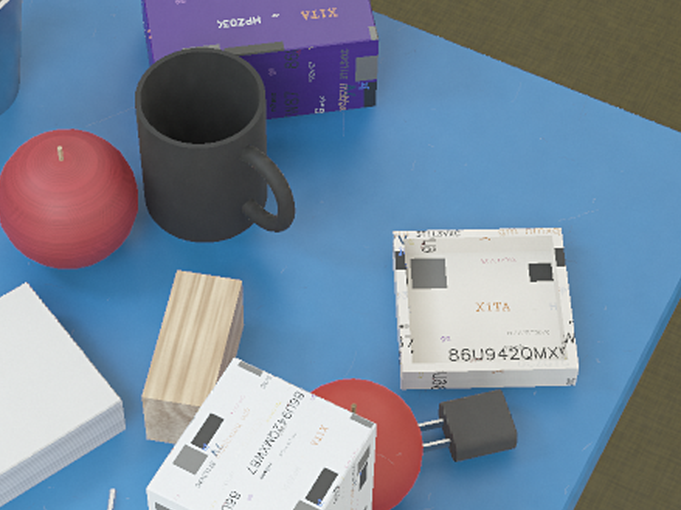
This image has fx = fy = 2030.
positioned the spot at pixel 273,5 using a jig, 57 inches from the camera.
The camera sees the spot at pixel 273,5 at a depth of 57 inches.
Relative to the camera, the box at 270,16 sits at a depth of 56.8 inches.
